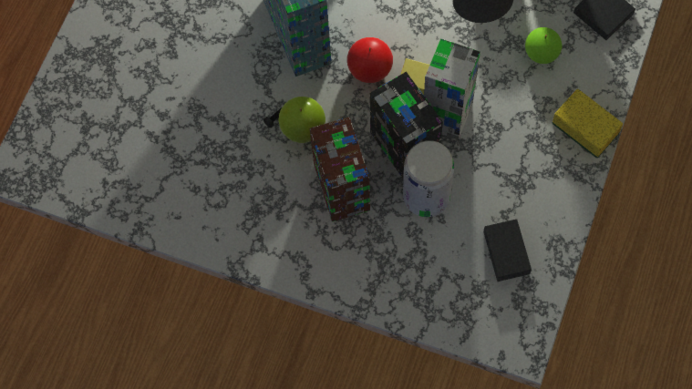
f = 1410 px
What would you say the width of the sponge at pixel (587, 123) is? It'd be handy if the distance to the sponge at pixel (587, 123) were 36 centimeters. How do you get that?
Distance: about 228.6 cm
Edges: (563, 104), (611, 141)
Apparent size = sqrt((611 - 563)^2 + (141 - 104)^2) = 61 px
Real size = distance * apparent size / focal length = 228.6 * 61 / 1410 = 9.9 cm
